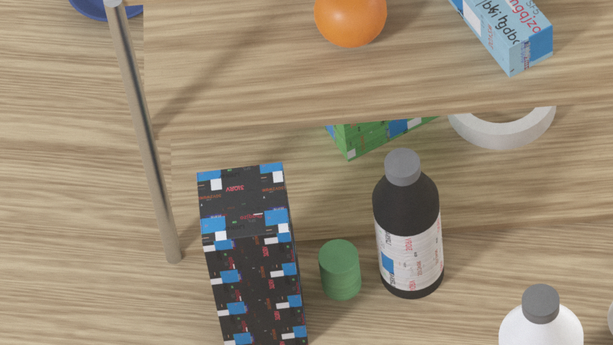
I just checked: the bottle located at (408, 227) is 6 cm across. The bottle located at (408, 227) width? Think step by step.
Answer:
Real size = 6.0 cm, as given
Answer: 6.0 cm
